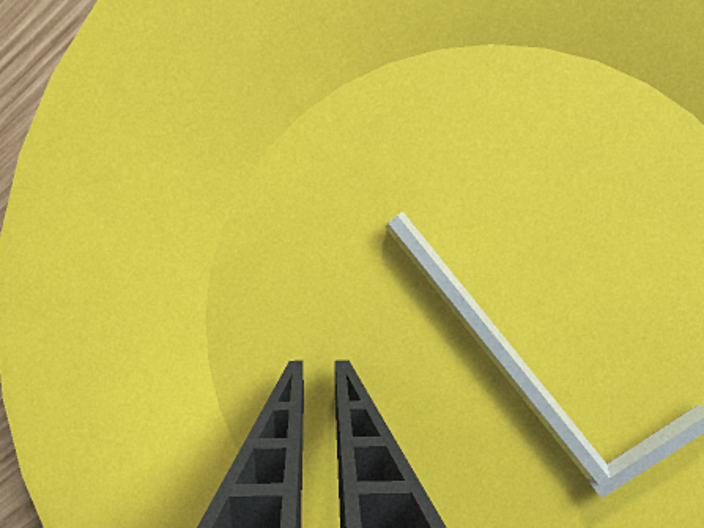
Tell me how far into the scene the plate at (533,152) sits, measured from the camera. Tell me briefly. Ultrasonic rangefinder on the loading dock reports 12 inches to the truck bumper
5 inches or so.
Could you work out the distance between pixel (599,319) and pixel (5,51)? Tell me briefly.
approx 7 inches
